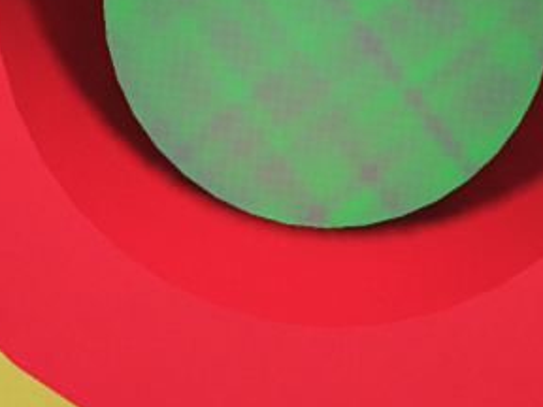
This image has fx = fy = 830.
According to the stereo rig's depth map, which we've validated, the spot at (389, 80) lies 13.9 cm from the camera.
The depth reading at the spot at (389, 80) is 13.9 cm.
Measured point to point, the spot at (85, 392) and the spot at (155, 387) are 0.8 cm apart.
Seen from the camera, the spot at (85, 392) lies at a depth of 10.1 cm.
